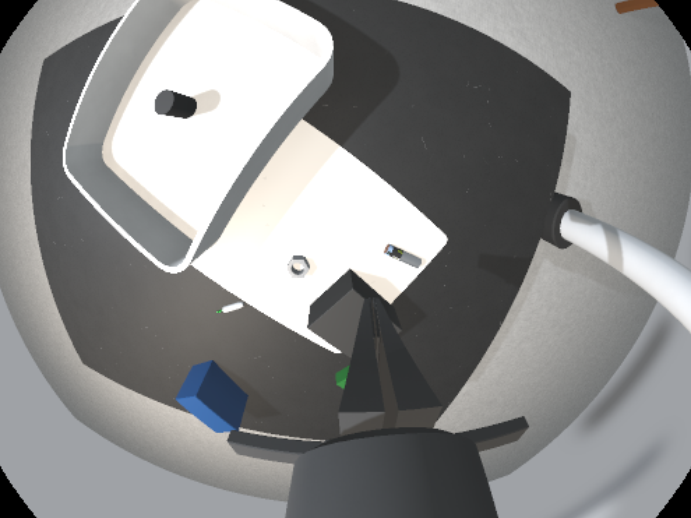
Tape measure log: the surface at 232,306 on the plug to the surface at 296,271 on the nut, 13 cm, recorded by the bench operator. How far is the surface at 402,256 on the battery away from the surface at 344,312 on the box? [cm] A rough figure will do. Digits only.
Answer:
11
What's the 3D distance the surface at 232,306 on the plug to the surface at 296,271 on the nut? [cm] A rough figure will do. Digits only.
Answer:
13
